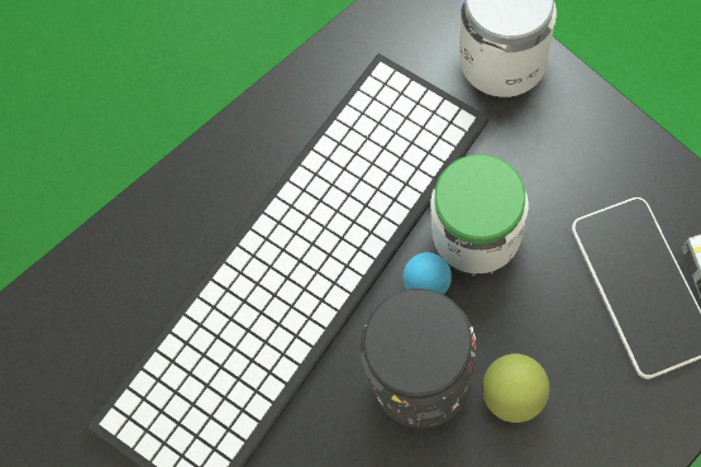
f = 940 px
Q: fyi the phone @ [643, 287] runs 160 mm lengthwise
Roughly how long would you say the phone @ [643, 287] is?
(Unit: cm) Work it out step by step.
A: True span: about 16.0 cm (as stated)
No estimate is needed, so the answer is 16.0 cm.
